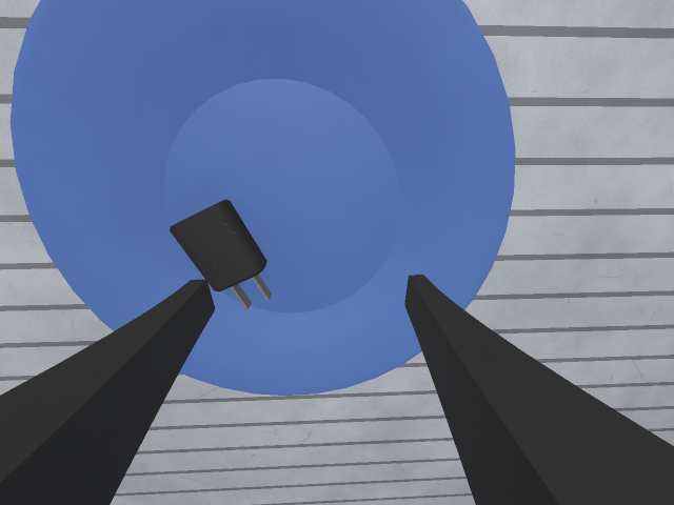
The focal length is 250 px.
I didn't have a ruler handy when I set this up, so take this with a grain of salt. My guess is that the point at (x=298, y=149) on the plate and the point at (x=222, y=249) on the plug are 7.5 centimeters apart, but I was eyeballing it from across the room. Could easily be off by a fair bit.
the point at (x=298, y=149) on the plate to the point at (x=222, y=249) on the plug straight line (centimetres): 5.9
